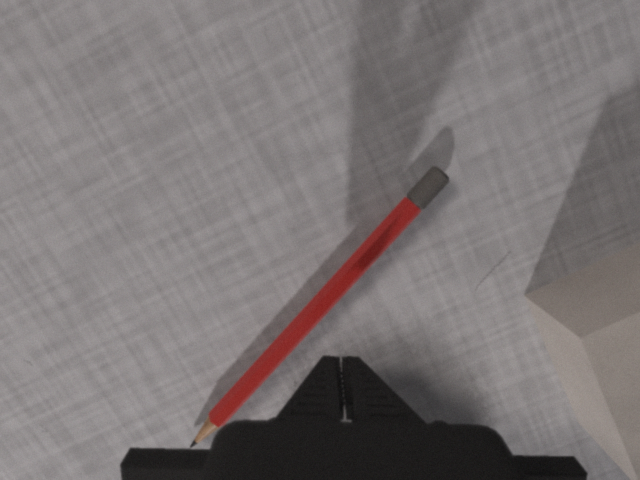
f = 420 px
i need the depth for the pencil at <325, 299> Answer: 15.8 cm
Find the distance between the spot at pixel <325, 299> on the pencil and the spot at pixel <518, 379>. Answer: 8.8 cm
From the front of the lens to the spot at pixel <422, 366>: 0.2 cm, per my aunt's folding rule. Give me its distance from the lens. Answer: That 0.2 cm doesn't fit this picture. I'd estimate 17.3 cm.
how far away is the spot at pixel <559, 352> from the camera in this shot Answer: 15.7 cm
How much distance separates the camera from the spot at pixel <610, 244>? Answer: 16.1 cm
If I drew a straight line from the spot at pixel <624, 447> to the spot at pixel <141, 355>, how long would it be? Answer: 17.6 cm
